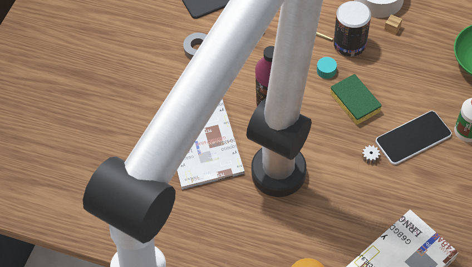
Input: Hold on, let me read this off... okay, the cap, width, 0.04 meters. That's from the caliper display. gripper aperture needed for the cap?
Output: 0.04 meters
